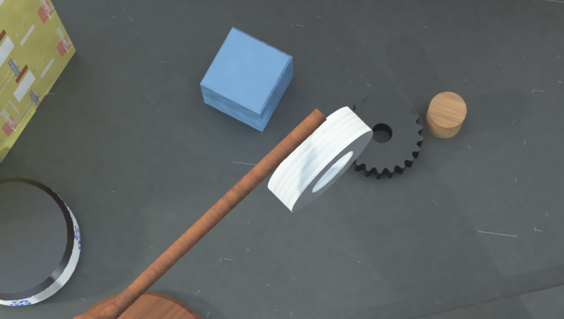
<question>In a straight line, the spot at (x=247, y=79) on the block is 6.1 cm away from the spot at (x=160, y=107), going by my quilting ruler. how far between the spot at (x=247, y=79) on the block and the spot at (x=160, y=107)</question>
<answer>6.1 cm</answer>
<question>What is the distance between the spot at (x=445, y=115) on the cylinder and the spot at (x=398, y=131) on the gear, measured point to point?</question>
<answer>2.7 cm</answer>
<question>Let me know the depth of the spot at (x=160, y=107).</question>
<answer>72.3 cm</answer>
